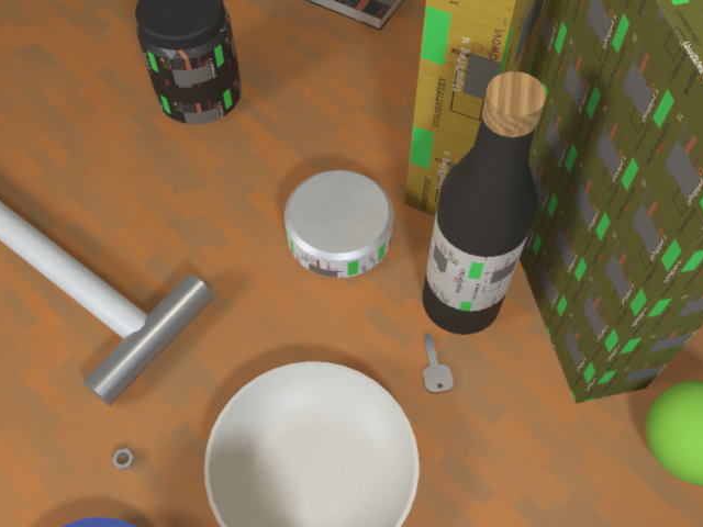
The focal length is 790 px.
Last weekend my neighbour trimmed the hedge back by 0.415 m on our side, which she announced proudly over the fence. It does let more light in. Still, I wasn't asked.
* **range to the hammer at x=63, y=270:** 0.592 m
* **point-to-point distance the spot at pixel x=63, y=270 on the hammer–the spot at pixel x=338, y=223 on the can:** 0.214 m
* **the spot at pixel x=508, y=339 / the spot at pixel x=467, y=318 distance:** 0.043 m
